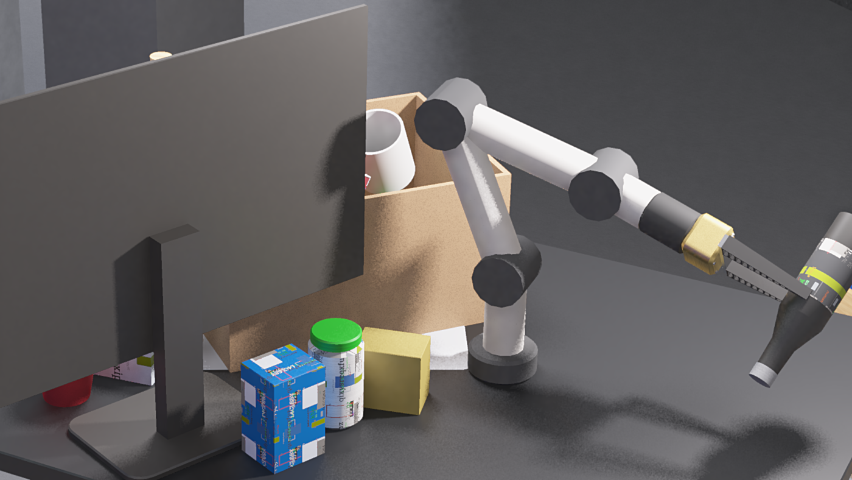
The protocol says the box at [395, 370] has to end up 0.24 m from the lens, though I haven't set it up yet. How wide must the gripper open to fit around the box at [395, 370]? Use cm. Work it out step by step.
Depth ≈ 256.6 cm
Opposite edges: (364, 370), (429, 372)
Size in the image = sqrt((429 - 364)^2 + (372 - 370)^2) = 65 px
Focal length ≈ 2030 px
Physical size = depth * size in the image / focal length = 256.6 * 65 / 2030 = 8.2 cm
